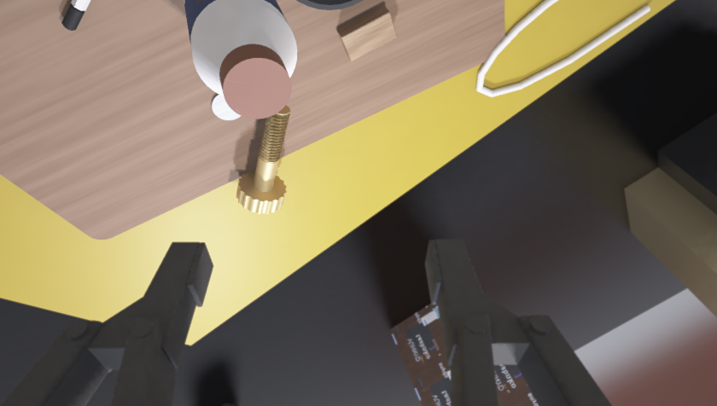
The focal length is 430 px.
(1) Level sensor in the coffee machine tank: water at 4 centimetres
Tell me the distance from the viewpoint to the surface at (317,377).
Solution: 250.1 centimetres
